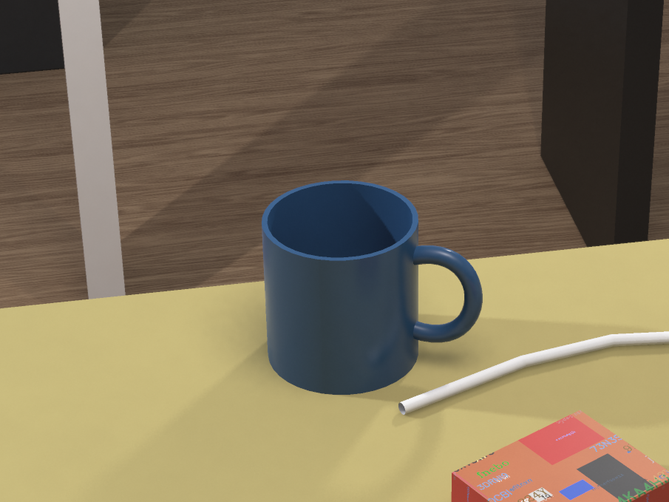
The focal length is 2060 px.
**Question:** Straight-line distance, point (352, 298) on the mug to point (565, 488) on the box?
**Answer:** 0.161 meters

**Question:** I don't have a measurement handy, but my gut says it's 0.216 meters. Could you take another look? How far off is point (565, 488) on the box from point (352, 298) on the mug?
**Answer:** 0.161 meters

